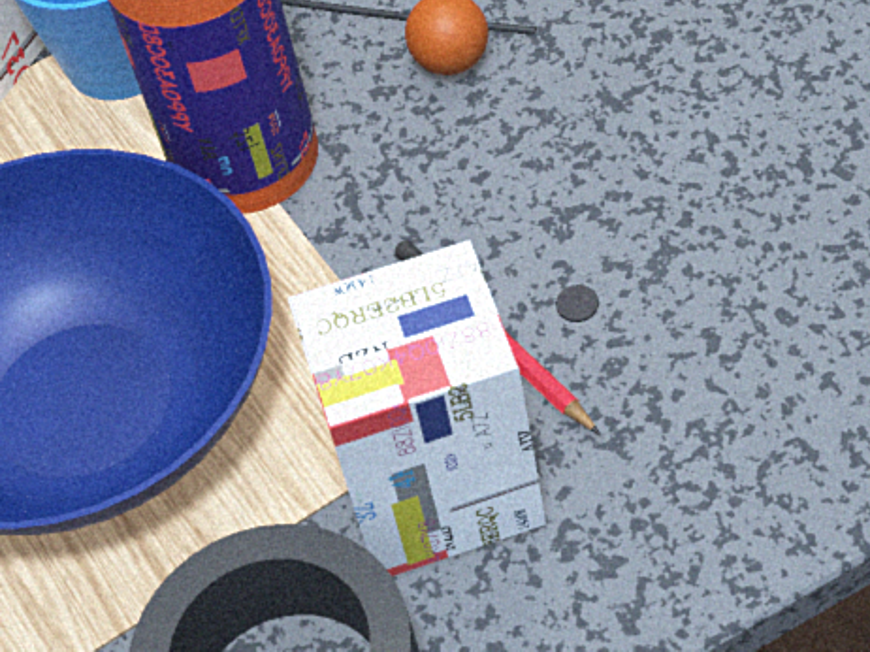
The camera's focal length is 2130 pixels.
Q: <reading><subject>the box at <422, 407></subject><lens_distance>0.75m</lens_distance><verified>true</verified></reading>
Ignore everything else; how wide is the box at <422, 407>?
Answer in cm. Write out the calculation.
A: Distance = 75.0 cm (as stated)
Opposite edges: (334, 438), (520, 379)
Apparent span = √((520 - 334)² + (438 - 379)²) = 195 px
True span = distance · apparent span / focal length = 75.0 · 195 / 2130 = 6.9 cm
